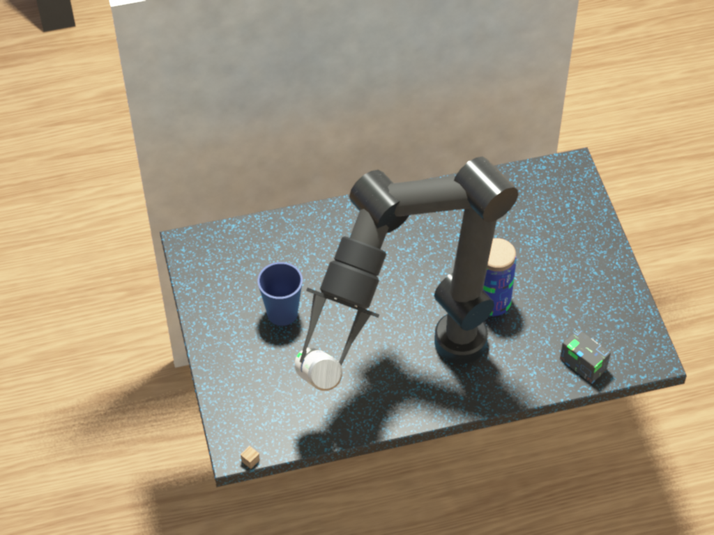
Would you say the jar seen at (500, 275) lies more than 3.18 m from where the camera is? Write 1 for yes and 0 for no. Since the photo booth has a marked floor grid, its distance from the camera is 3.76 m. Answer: 1
